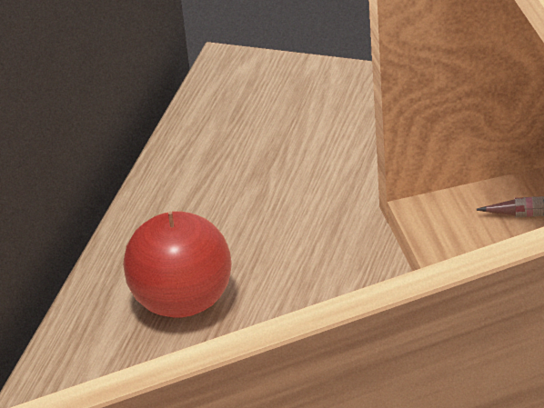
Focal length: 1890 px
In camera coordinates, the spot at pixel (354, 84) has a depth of 130.6cm.
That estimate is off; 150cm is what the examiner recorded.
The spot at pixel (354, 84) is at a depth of 150cm.
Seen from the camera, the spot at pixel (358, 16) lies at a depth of 286.6cm.
